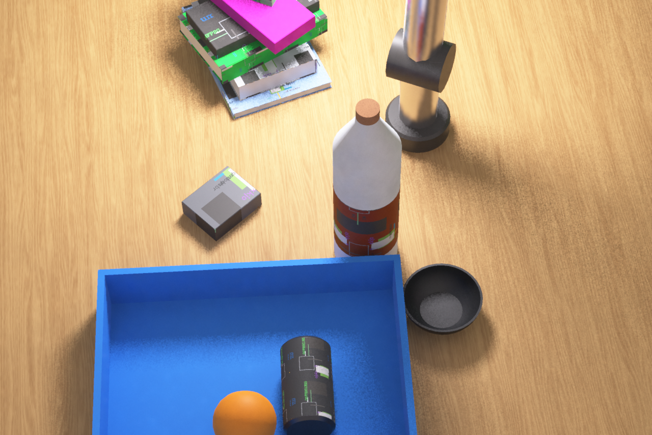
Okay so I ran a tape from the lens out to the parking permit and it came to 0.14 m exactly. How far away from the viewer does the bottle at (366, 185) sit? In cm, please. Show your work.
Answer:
Actual size ≈ 8.5 cm
Opposite edges: (333, 178), (400, 178)
Size in pixels = 400 − 333 = 67 px
Focal length ≈ 1580 px
Depth = focal length × actual size / size in pixels = 1580 × 8.5 / 67 = 200.4 cm
